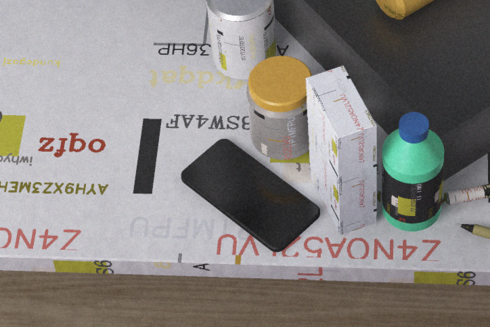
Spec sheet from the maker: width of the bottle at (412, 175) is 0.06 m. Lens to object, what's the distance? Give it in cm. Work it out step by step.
Physical span ≈ 6.0 cm, as given
Opposite edges: (382, 171), (442, 171)
Span in pixels = 442 - 382 = 60 px
Focal length ≈ 1710 px
Distance from the camera = focal length * physical span / span in pixels = 1710 * 6.0 / 60 = 171.0 cm
